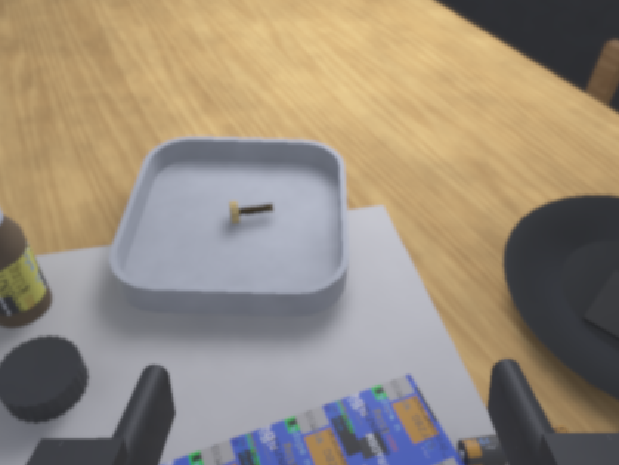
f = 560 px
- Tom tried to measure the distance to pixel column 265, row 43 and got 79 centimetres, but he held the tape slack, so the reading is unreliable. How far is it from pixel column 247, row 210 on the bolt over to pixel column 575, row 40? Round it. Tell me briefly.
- Straight line: 261 centimetres.
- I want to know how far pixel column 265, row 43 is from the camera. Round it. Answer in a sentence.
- I'd estimate 71 centimetres.
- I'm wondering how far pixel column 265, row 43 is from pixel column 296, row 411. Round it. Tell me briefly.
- About 51 centimetres apart.
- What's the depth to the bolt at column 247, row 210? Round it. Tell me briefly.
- About 46 centimetres from the camera.
